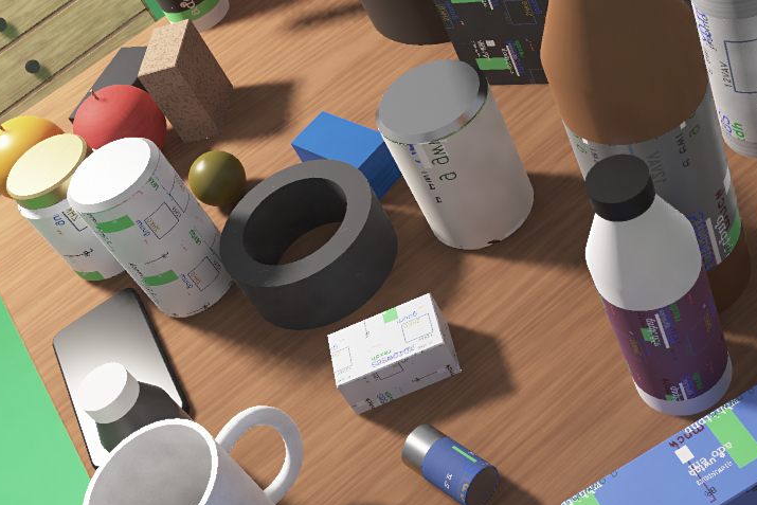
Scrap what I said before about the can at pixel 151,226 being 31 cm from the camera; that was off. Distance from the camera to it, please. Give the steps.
Physical size: about 6.3 cm
Endpoints: (118, 259), (192, 195)
Size in the image = sqrt((192 - 118)^2 + (259 - 195)^2) = 98 px
Focal length: about 1070 px
Distance from the camera = focal length * physical size / size in the image = 1070 * 6.3 / 98 = 68.8 cm
